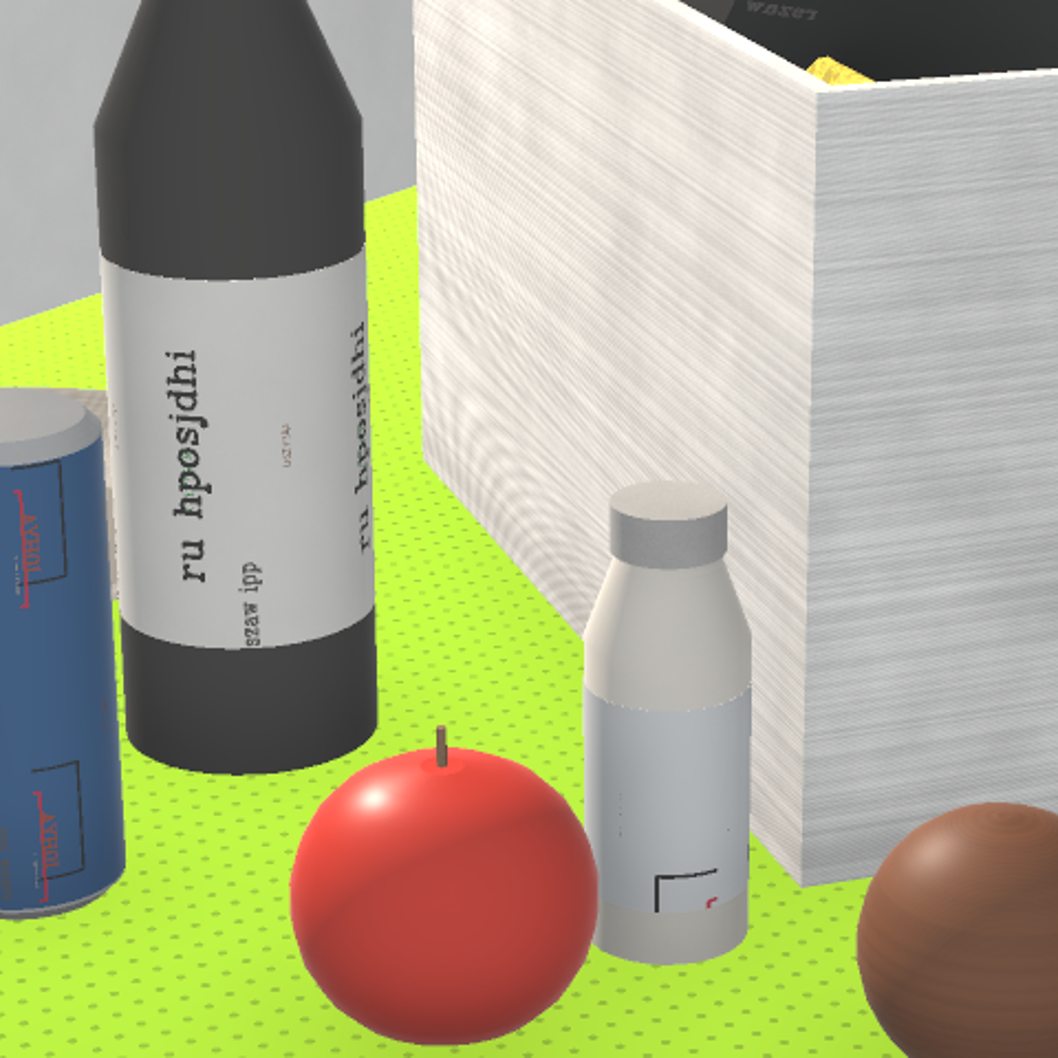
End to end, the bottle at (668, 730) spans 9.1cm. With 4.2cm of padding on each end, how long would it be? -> 17.5cm
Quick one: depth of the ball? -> 56.8cm
